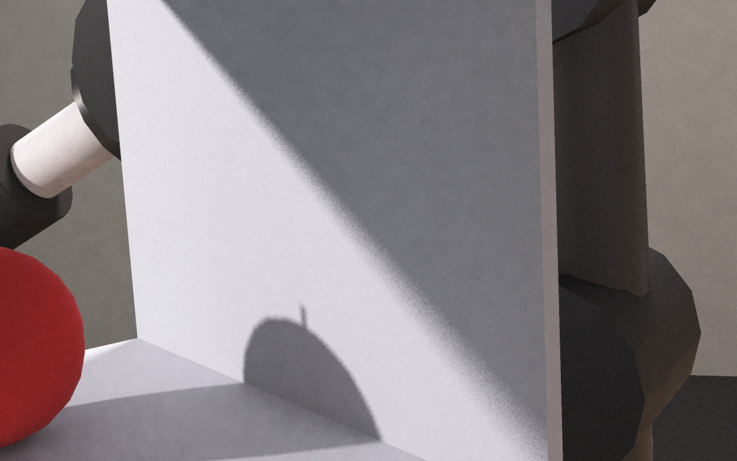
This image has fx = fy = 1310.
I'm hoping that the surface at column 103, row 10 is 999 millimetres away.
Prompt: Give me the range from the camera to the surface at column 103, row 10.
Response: 714 millimetres

